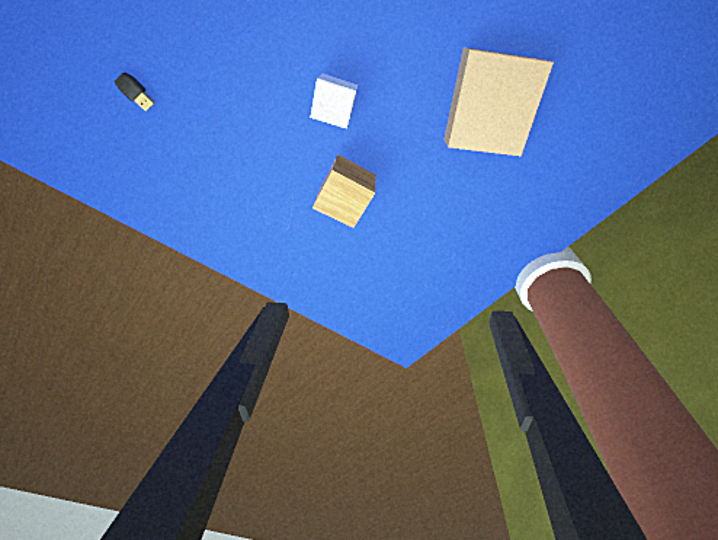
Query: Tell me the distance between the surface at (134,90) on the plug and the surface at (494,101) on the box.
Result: 323 mm
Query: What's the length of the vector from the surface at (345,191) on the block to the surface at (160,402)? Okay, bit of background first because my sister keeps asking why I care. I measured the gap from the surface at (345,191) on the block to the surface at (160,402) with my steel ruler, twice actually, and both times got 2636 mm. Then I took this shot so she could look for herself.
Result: 2636 mm
